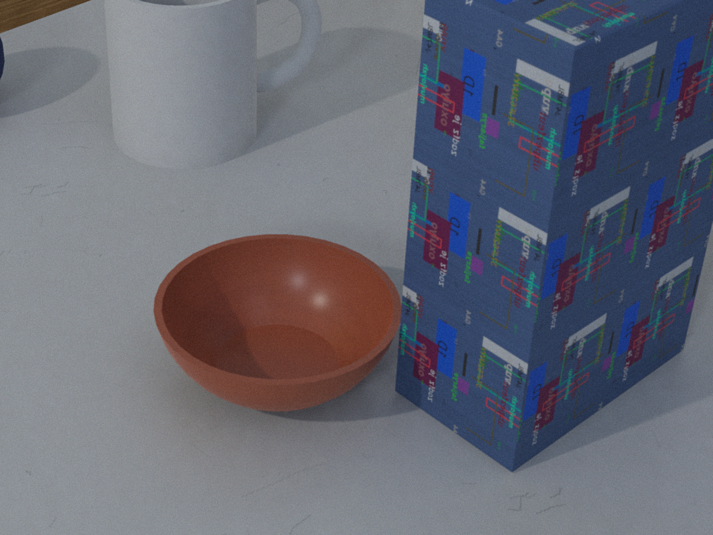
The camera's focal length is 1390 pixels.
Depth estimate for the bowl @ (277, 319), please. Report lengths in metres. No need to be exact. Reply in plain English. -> The camera is separated from the bowl @ (277, 319) by 0.55 m.
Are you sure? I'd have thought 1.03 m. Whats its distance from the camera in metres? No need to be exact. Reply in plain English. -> Relative to the camera, the bowl @ (277, 319) sits at a depth of 0.55 m.
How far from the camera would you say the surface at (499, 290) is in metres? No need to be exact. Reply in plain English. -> Seen from the camera, the surface at (499, 290) lies at a depth of 0.46 m.
